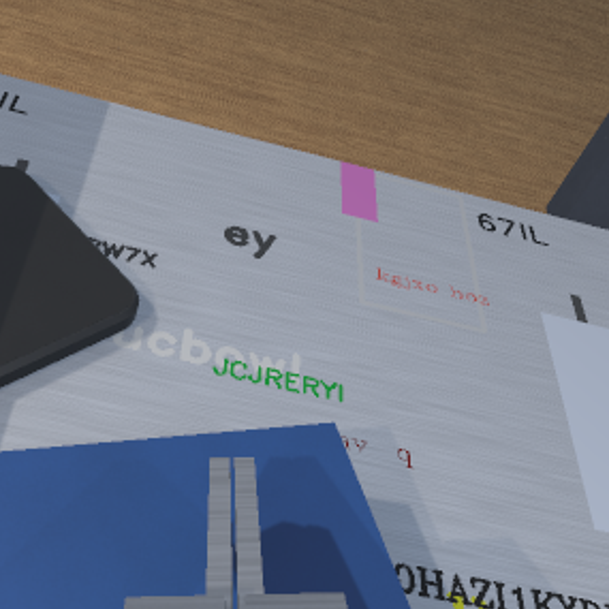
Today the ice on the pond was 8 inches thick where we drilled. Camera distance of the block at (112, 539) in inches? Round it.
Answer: 7
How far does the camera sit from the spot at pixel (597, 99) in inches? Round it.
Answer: 106
